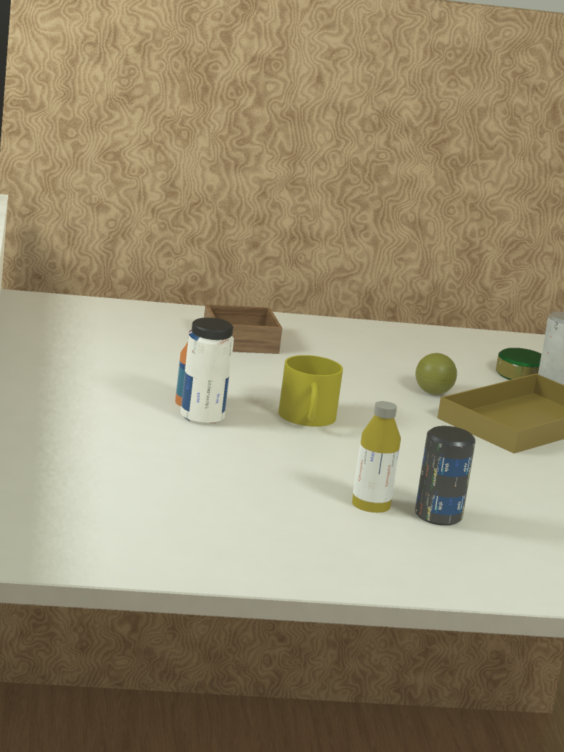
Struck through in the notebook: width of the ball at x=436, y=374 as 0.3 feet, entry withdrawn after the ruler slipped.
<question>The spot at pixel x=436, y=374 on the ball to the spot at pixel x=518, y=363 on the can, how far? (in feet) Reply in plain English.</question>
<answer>Around 0.6 feet.</answer>
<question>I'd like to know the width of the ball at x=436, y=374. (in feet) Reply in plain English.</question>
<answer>roughly 0.2 feet</answer>
